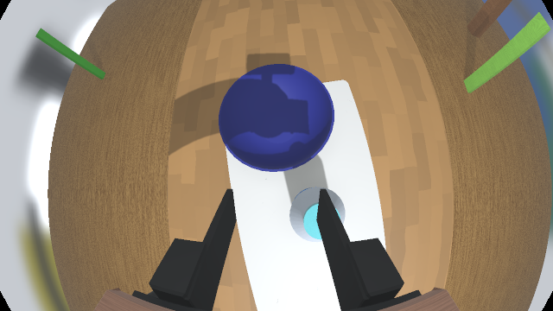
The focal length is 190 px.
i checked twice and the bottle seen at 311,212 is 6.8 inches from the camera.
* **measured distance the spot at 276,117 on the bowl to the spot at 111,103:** 111.1 inches
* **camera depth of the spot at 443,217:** 11 inches
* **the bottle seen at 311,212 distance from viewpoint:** 6.8 inches
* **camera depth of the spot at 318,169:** 12.9 inches
